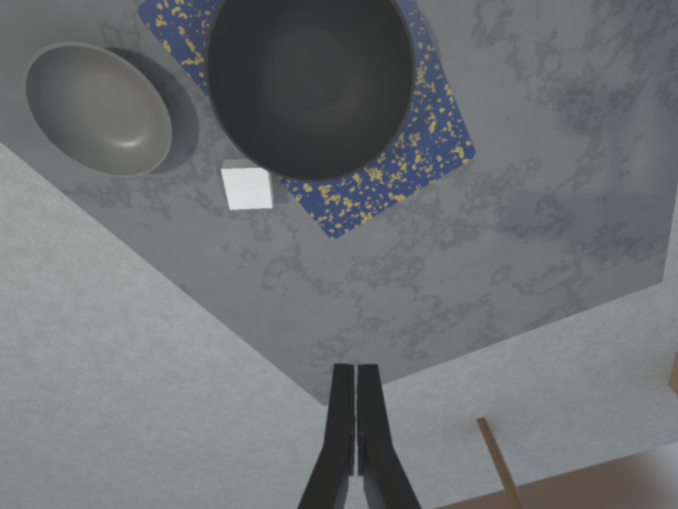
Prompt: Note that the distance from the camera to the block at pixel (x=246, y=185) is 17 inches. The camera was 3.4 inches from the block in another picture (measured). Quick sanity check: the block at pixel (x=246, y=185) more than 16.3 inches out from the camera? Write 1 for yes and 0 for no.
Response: 1

